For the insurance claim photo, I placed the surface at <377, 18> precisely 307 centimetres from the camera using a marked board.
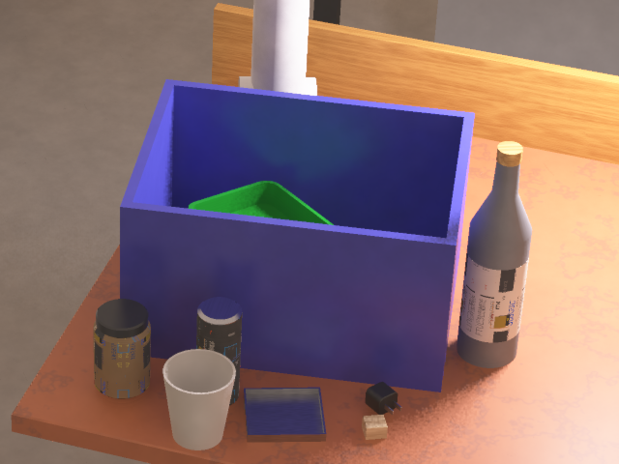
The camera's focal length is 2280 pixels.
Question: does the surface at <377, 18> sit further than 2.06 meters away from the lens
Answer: yes

